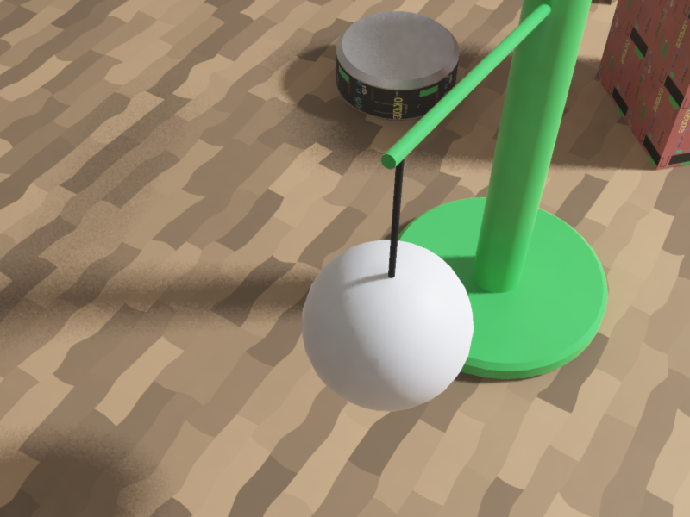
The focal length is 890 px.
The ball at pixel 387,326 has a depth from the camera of 0.316 m.
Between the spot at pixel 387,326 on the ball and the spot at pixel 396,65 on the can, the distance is 0.322 m.
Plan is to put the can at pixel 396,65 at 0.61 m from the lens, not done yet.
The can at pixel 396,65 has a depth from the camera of 0.599 m.
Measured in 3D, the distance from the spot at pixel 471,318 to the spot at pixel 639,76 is 0.32 m.
